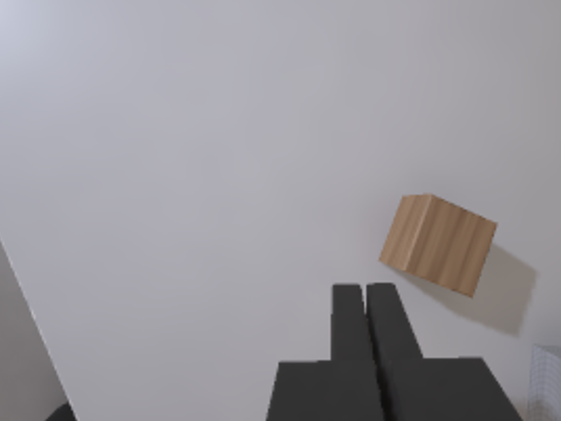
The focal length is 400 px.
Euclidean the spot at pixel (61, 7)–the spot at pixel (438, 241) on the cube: 9.2 in
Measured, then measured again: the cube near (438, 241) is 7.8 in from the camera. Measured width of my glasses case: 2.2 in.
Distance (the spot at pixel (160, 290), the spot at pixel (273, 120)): 4.4 in
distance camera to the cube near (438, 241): 7.8 in
